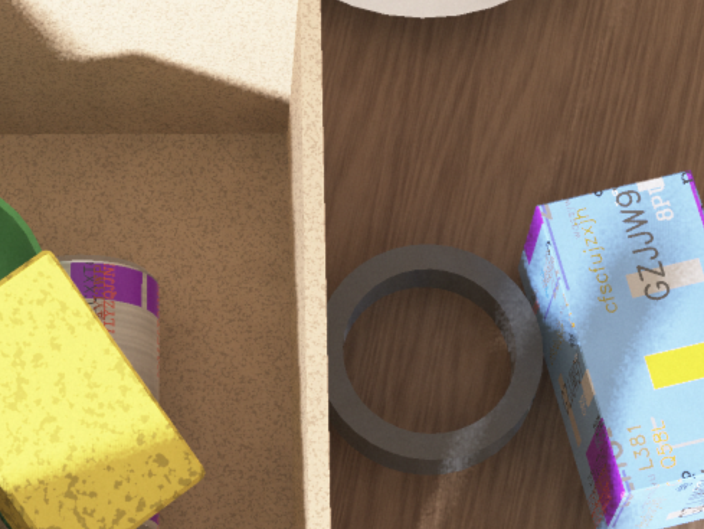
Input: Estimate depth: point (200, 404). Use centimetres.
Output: 133.9
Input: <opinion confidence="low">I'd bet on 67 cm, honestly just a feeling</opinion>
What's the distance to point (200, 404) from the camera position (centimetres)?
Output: 133.9
